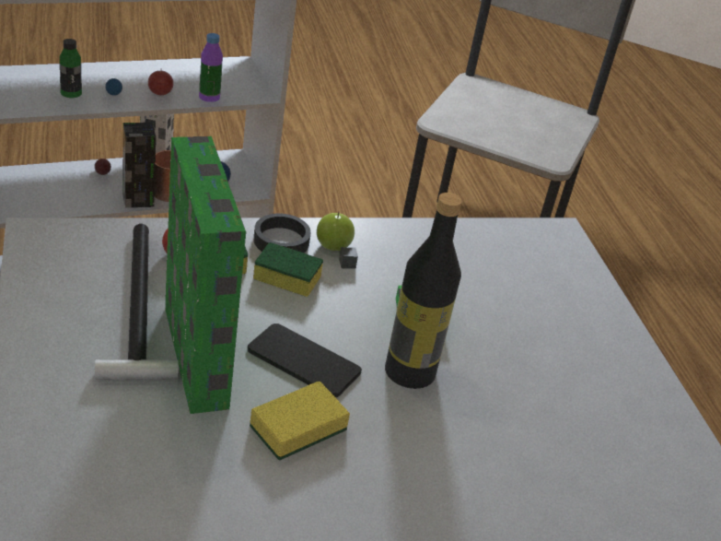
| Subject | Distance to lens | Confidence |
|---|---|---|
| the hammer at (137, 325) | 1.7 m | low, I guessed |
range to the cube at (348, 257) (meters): 1.7
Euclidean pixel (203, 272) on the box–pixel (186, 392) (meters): 0.2
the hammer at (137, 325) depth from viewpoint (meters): 1.5
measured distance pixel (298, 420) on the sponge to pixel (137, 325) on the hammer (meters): 0.3
